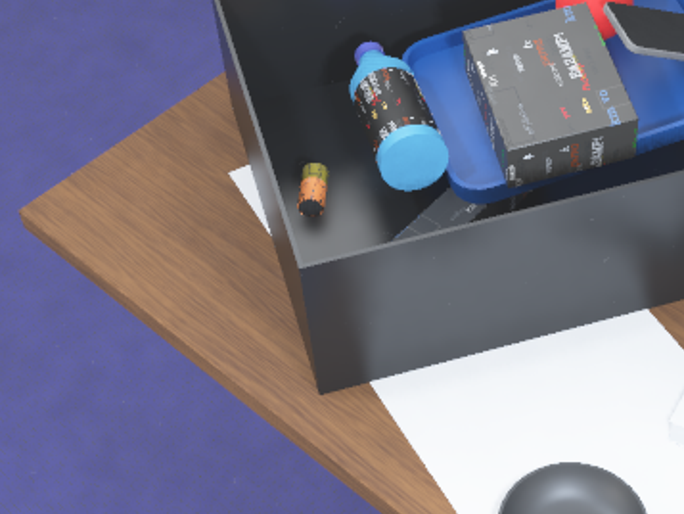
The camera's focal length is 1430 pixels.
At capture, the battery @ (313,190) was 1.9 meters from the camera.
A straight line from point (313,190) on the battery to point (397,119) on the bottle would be 0.17 meters long.
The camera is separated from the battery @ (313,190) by 1.9 meters.
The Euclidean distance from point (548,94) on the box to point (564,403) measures 0.38 meters.
